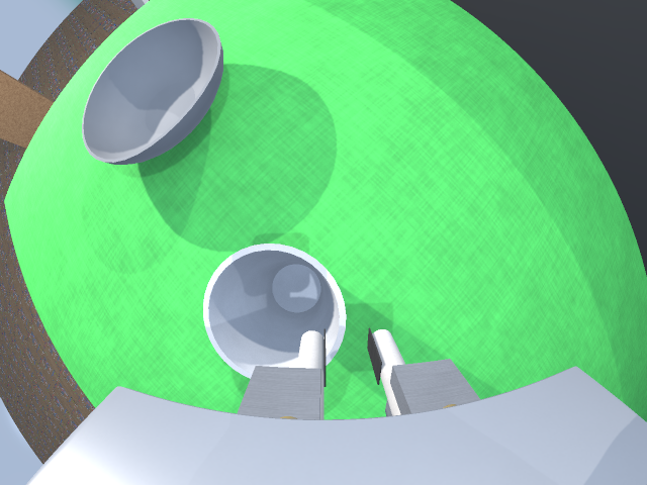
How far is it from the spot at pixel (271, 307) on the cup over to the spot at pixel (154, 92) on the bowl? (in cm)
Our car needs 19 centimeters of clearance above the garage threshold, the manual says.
28.2 cm
